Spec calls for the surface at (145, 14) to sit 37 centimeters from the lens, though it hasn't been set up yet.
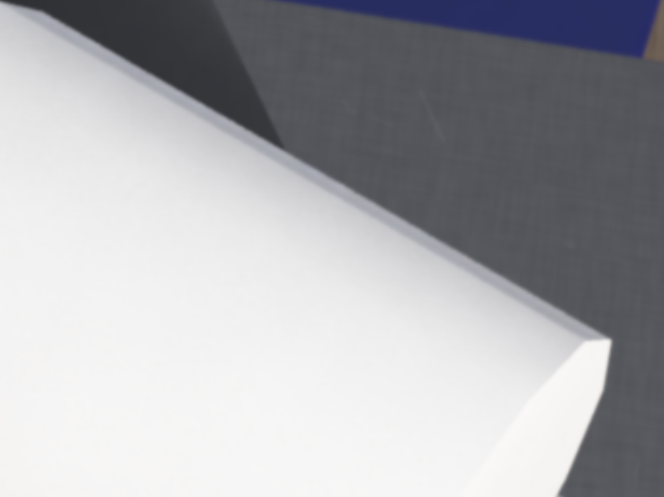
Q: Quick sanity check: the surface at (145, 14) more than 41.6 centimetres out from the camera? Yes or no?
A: Yes
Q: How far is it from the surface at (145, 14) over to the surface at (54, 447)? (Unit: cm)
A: 13.4 centimetres
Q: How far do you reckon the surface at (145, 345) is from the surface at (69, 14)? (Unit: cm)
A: 12.5 centimetres
